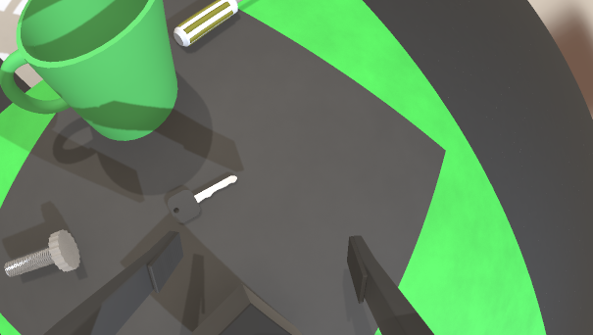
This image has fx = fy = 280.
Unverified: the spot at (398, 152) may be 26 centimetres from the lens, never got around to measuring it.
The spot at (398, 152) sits 24.7 centimetres from the camera.
